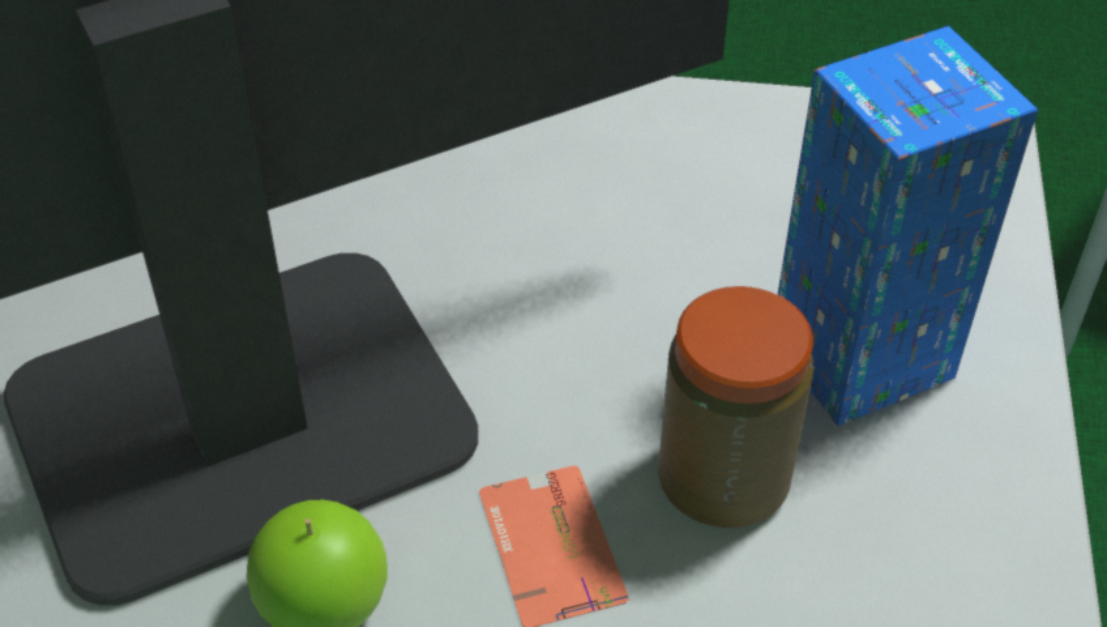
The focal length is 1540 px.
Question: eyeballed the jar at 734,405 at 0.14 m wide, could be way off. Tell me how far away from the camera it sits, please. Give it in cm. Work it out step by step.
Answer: Physical size ≈ 6.5 cm
Endpoints: (665, 400), (804, 413)
Size in pixels = √((804 − 665)² + (413 − 400)²) = 140 px
Distance from the camera = focal length × physical size ÷ size in pixels = 1540 × 6.5 ÷ 140 = 71.5 cm
